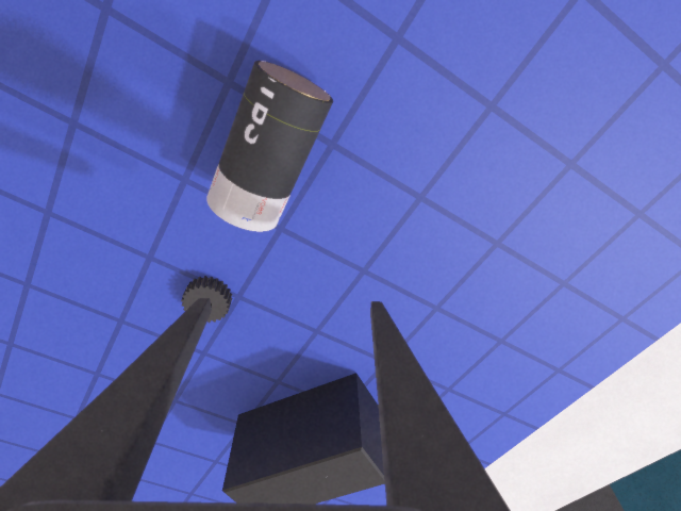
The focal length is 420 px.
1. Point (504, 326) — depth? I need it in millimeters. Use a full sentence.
Seen from the camera, point (504, 326) lies at a depth of 255 millimeters.
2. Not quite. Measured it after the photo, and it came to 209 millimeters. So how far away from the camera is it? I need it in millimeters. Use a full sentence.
The z-distance from the camera to point (504, 326) is 209 millimeters.
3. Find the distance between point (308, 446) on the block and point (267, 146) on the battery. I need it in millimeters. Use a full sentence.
Taking depth into account, point (308, 446) on the block and point (267, 146) on the battery are 142 millimeters apart.
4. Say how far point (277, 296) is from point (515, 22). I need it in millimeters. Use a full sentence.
Taking depth into account, point (277, 296) and point (515, 22) are 141 millimeters apart.
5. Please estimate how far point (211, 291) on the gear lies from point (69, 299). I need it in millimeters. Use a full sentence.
The direct distance between point (211, 291) on the gear and point (69, 299) works out to 69 millimeters.
